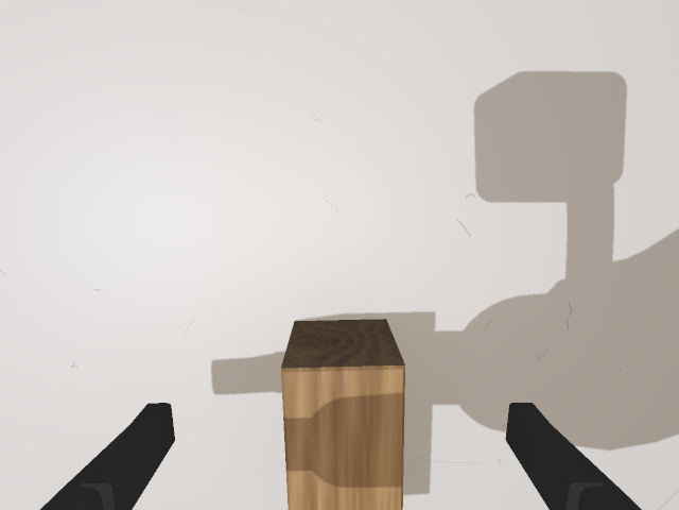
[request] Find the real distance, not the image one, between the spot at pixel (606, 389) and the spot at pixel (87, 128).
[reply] It's about 20.9 cm.
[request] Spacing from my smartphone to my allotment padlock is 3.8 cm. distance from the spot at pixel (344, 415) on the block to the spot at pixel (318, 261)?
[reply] Roughly 5.1 cm in a straight line.
